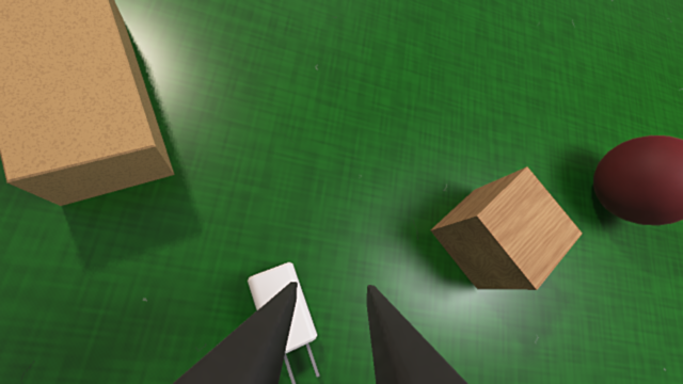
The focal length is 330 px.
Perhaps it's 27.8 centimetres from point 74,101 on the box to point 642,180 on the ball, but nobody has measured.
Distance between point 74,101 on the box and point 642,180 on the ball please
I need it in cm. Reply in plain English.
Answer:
The distance is about 33.6 centimetres.
